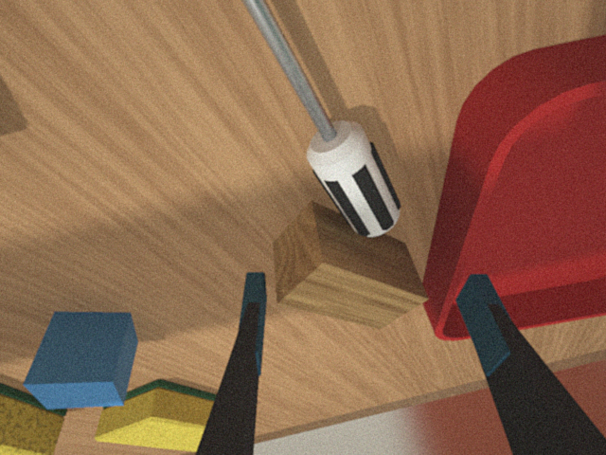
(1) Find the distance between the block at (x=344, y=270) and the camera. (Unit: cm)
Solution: Depth: 13 cm.
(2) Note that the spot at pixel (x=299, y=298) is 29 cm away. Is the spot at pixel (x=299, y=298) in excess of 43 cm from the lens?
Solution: no
